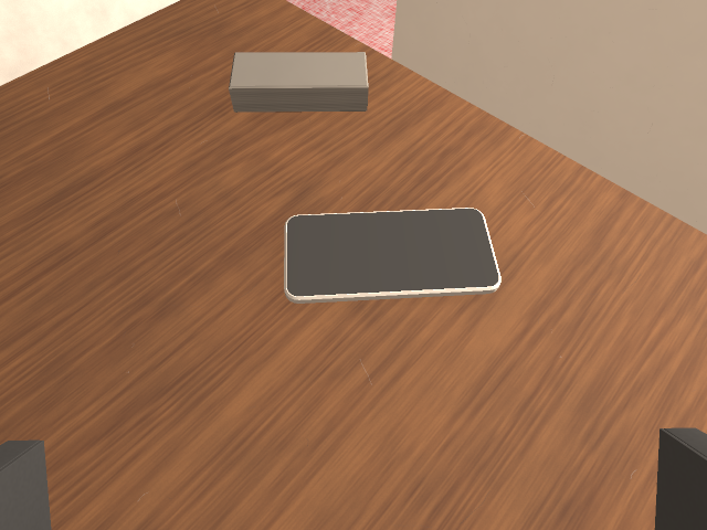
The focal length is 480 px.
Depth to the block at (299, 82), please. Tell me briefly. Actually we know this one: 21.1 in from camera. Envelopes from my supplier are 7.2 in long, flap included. The camera is separated from the block at (299, 82) by 21.1 in.
